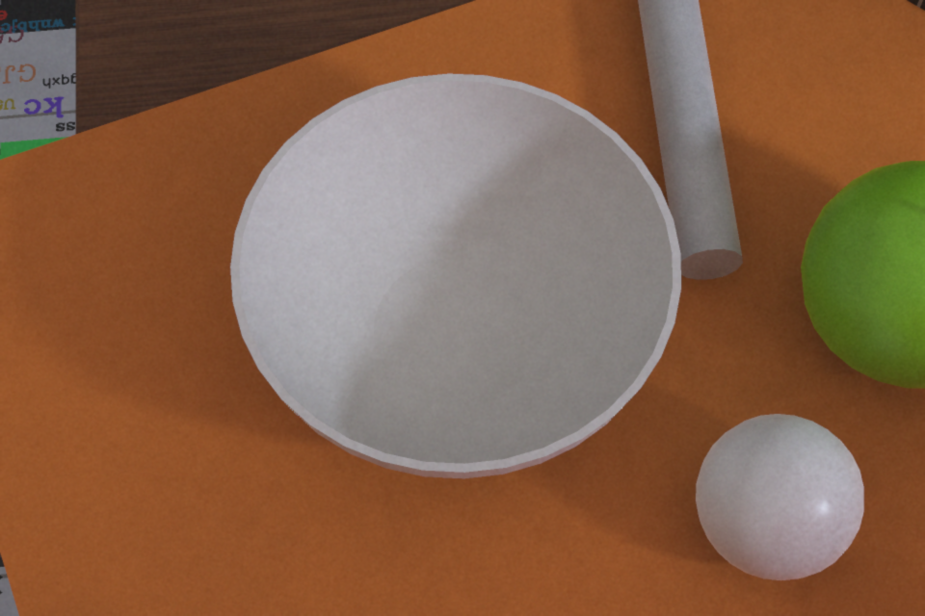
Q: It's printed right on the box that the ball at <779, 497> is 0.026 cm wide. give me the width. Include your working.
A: 0.026 cm can't be right, so I'll go by the picture.
Distance from the camera: about 52.5 cm
Opposite edges: (720, 437), (839, 557)
Size in pixels = sqrt((839 - 720)^2 + (557 - 437)^2) = 169 px
Focal length: about 1560 px
Real size = distance from the camera * size in pixels / focal length = 52.5 * 169 / 1560 = 5.7 cm
